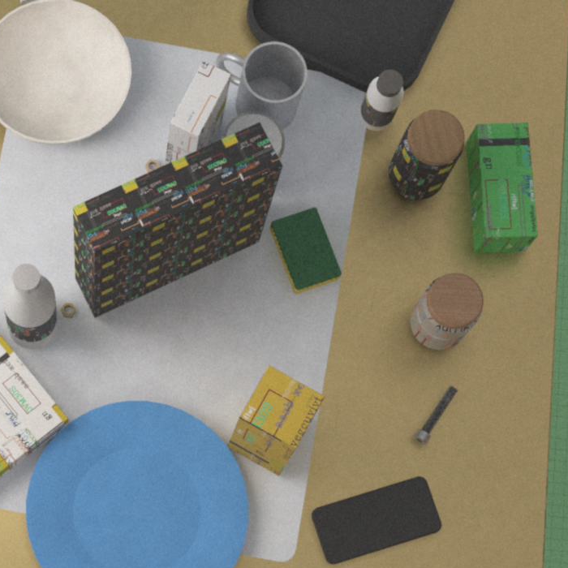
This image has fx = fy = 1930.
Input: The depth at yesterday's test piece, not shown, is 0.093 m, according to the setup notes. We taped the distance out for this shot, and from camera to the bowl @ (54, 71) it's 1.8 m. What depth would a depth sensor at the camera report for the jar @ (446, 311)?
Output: 1.66 m
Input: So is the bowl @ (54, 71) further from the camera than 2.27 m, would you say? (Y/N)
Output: N
